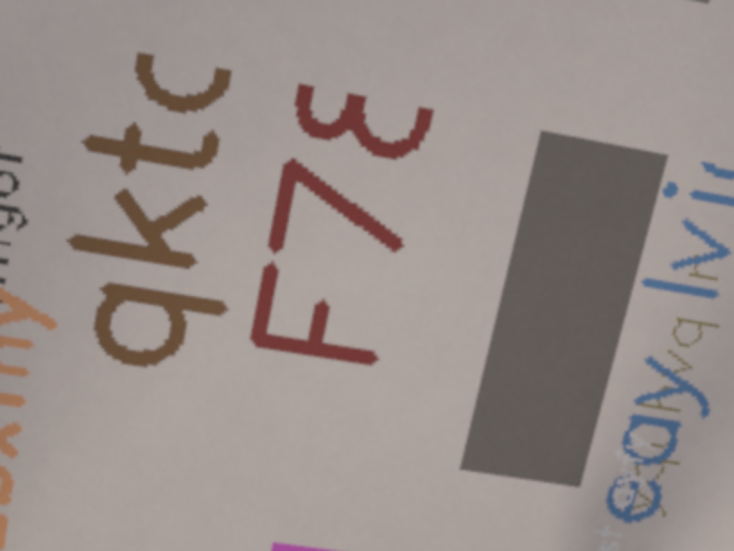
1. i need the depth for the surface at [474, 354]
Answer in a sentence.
The depth is 97 mm.
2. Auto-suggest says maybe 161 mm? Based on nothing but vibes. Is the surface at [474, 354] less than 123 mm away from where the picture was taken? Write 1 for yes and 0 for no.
1
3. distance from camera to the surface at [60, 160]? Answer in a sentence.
It's roughly 85 mm from the lens.
